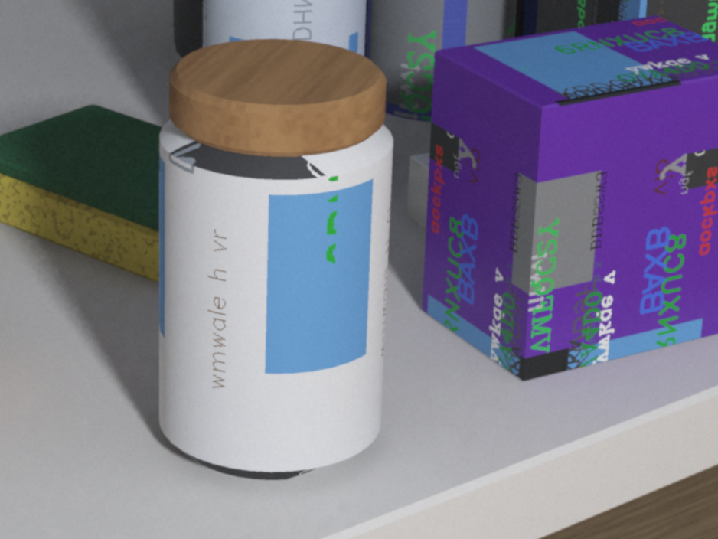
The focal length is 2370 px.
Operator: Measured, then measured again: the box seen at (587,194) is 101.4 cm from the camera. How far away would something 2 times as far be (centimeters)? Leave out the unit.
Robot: 202.8
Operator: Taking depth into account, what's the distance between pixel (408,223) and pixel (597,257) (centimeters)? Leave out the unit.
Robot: 18.4
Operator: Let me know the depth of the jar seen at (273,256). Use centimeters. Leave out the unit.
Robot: 89.9
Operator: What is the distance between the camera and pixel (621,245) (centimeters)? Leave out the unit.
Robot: 103.5
